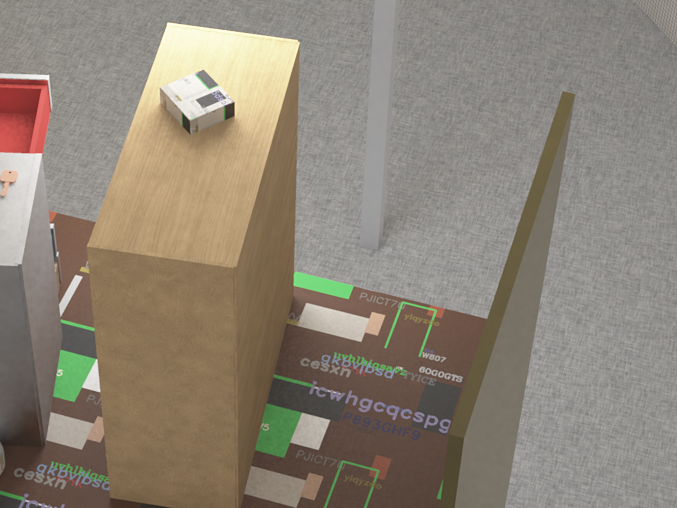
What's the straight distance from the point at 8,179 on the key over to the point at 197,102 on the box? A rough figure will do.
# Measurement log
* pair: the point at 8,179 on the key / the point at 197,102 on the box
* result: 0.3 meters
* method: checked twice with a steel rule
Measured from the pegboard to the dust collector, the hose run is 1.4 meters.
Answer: 0.3 meters
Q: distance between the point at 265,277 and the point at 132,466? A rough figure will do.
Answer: About 0.3 meters
